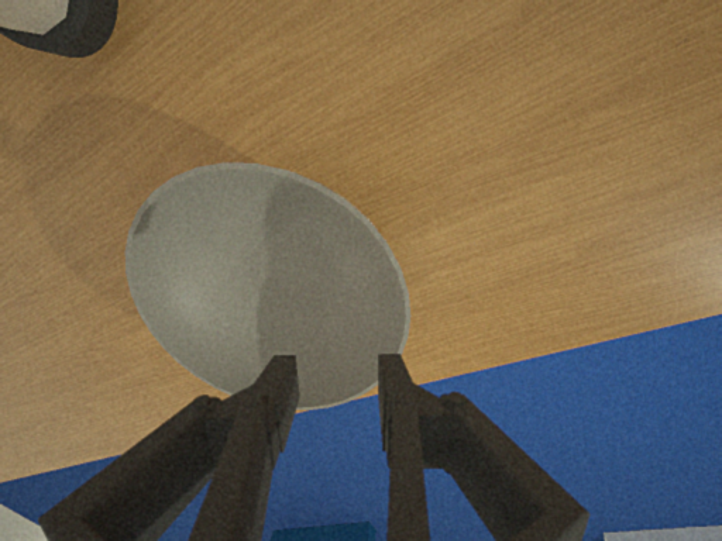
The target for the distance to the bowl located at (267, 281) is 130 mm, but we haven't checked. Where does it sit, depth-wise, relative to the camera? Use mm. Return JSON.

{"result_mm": 236}

